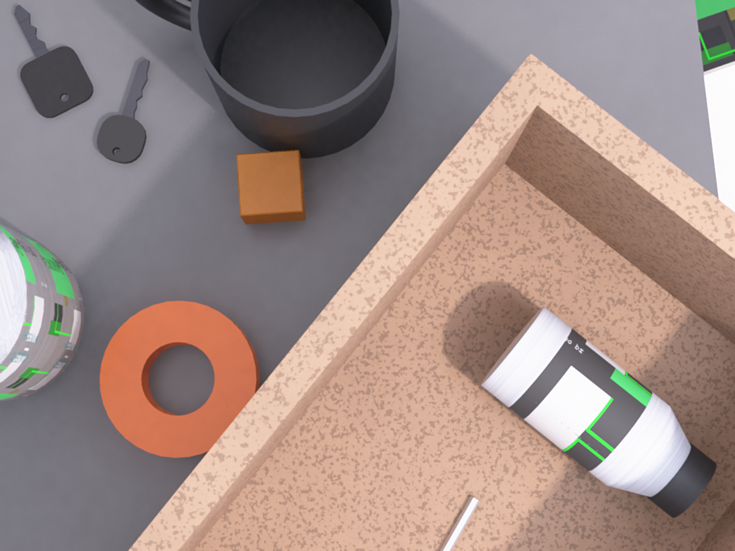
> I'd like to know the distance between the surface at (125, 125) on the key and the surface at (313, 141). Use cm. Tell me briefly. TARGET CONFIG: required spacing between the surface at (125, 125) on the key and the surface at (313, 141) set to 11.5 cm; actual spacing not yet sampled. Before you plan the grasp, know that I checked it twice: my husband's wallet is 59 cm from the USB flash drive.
Just about 9.4 cm.
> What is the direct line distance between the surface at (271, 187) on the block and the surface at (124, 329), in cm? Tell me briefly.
Approximately 8.9 cm.
